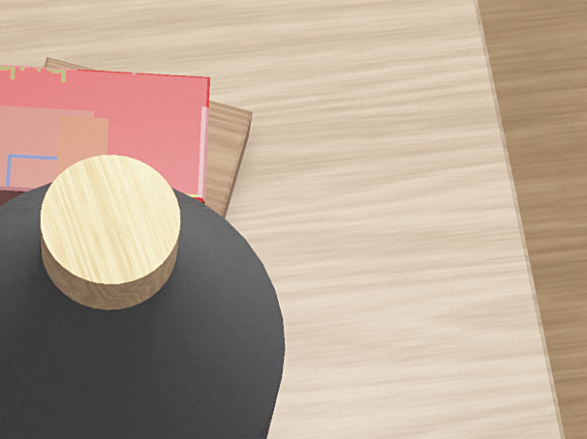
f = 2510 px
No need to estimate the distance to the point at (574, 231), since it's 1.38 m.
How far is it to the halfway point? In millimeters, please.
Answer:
It works out to 690 mm.
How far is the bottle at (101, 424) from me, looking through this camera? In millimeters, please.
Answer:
That's 490 mm.
